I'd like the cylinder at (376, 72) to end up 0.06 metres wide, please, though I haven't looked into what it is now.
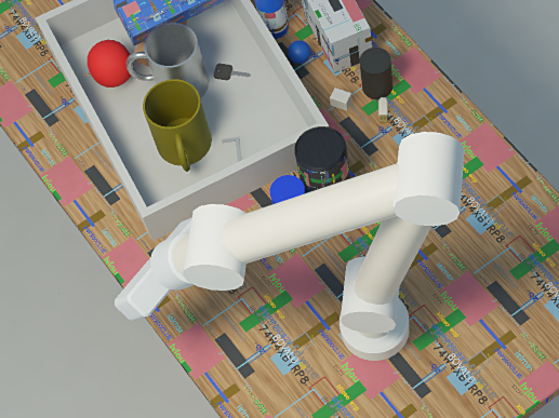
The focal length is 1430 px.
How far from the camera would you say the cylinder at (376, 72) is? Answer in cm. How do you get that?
Actual span ≈ 4.3 cm
Opposite edges: (361, 74), (390, 72)
Span in pixels = √((390 − 361)² + (74 − 72)²) = 29 px
Distance from the camera = focal length × actual span / span in pixels = 1430 × 4.3 / 29 = 212.0 cm
